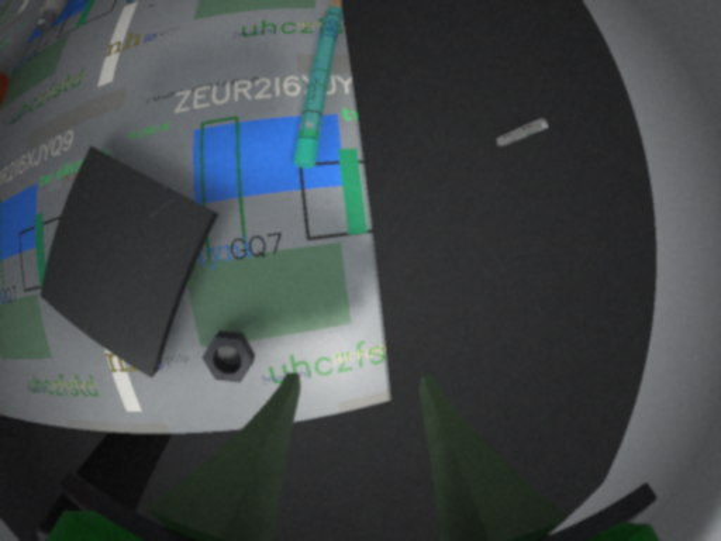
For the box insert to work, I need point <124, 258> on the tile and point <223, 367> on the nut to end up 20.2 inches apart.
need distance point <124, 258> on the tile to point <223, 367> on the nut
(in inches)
2.5 inches

